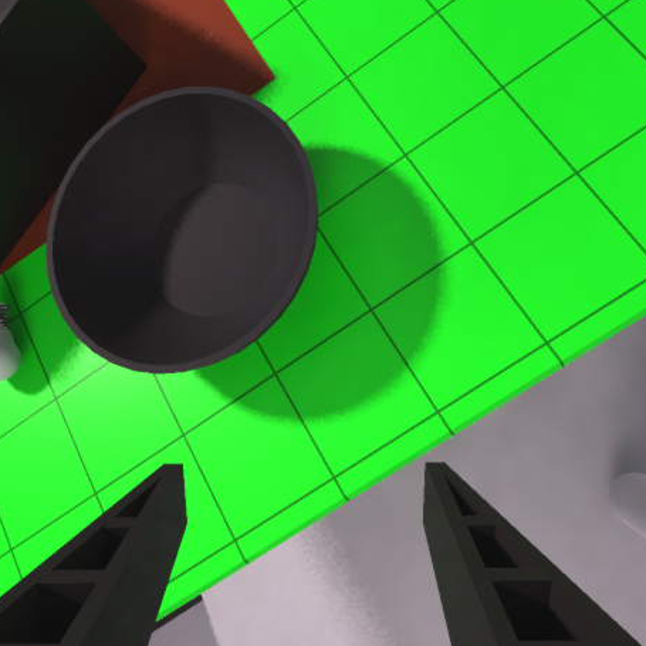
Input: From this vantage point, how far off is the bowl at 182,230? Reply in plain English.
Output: Maybe 247 mm.
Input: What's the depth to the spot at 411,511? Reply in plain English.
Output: Close to 1077 mm.
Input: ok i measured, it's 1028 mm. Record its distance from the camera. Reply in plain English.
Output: 1028 mm from the camera.
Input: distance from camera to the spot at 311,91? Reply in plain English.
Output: 235 mm from the camera.
